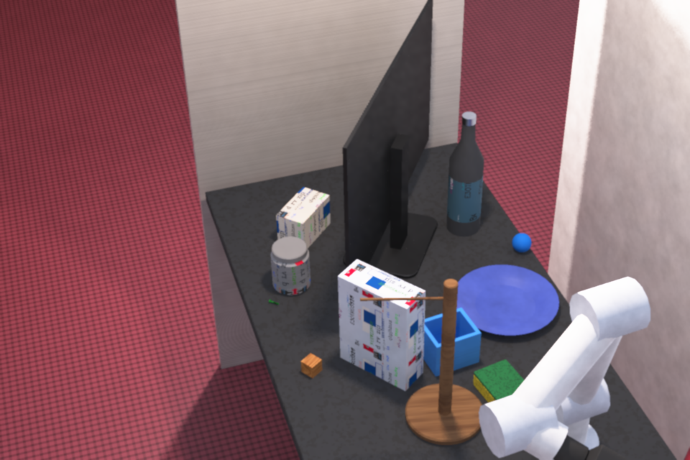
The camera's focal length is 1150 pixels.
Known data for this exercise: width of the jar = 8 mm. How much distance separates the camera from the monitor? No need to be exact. roughly 241 cm
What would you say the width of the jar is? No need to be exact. It looks closer to 8 cm, so I'd double-check that 8 mm.
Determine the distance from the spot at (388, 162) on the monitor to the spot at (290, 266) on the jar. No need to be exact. roughly 30 cm
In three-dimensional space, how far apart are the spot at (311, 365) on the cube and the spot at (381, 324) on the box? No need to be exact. roughly 18 cm
